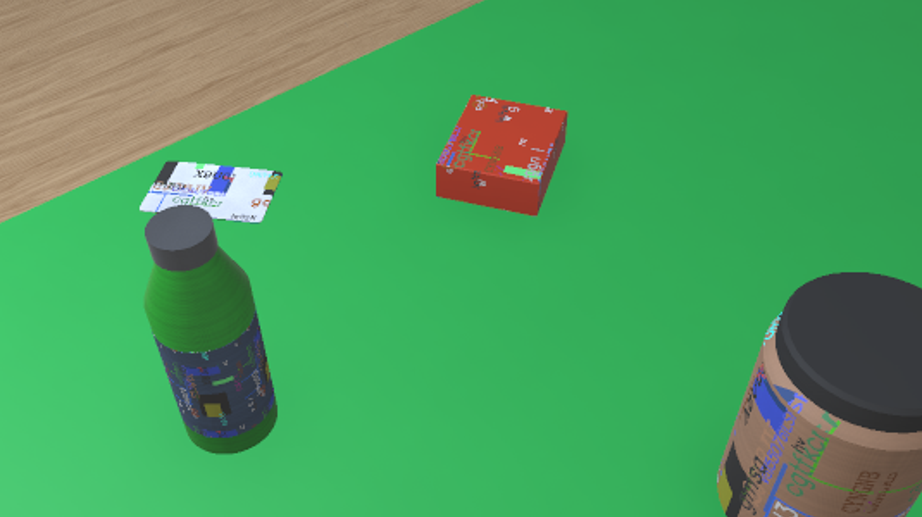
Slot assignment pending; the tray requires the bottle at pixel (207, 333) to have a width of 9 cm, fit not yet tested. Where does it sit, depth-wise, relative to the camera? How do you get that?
Real size ≈ 4.8 cm
Endpoints: (157, 345), (255, 313)
Size in the image = √((255 − 157)² + (345 − 313)²) = 103 px
Focal length ≈ 960 px
Distance from the camera = focal length × real size / size in the image = 960 × 4.8 / 103 = 44.7 cm
